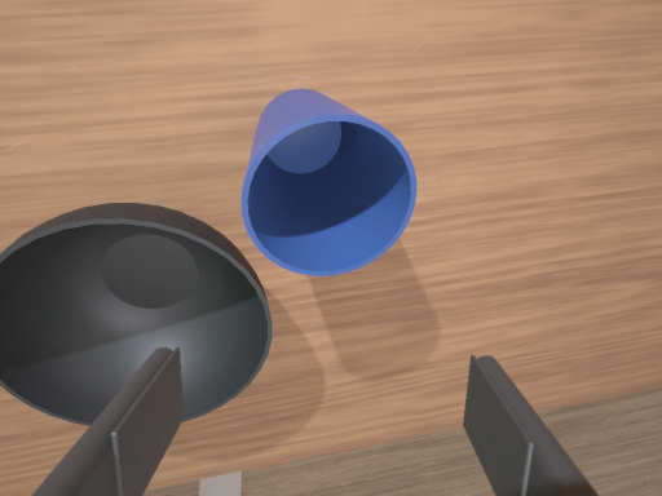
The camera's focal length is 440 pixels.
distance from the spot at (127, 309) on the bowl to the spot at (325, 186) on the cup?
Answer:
18 centimetres.
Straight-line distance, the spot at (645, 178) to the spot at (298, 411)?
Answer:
38.2 centimetres.
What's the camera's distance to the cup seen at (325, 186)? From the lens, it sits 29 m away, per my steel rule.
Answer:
I think there's been a mix-up: it looks like 28.8 centimetres, not 29 m.
